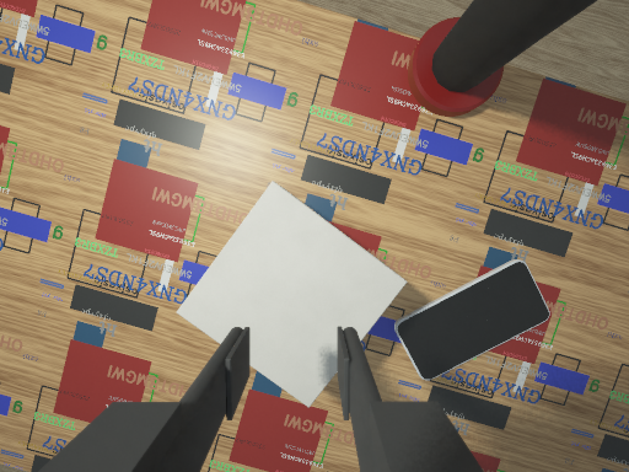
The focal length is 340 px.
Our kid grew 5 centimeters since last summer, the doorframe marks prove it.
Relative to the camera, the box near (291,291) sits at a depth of 26 centimeters.
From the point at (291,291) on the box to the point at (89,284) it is 25 centimeters.
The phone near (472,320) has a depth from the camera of 36 centimeters.
